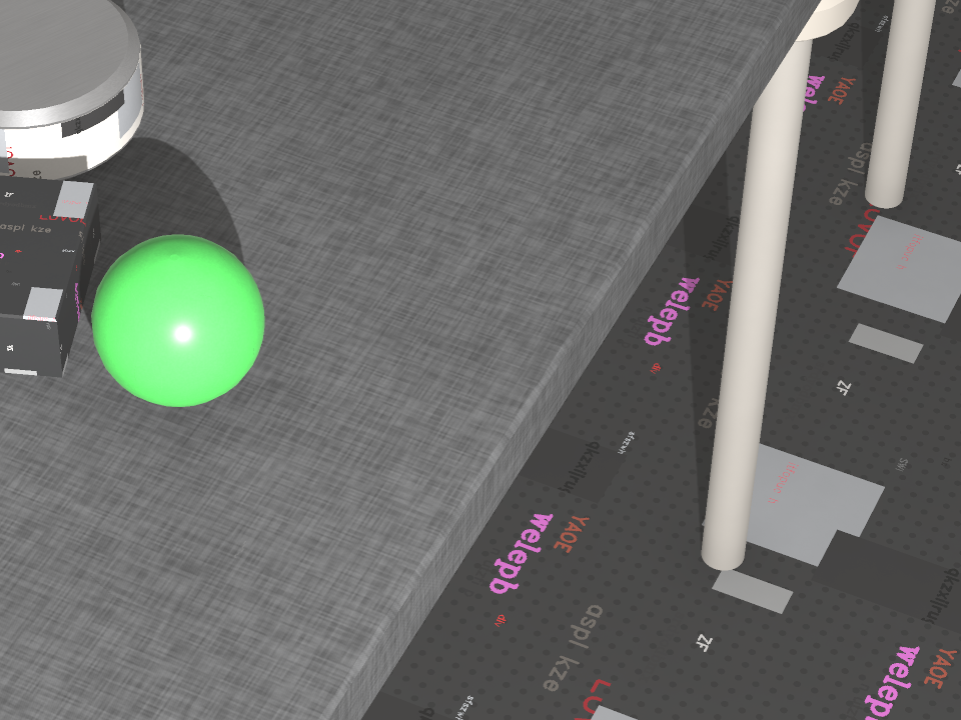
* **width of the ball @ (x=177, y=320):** 0.05 metres
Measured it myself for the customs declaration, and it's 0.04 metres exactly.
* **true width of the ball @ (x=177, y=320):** 0.04 metres
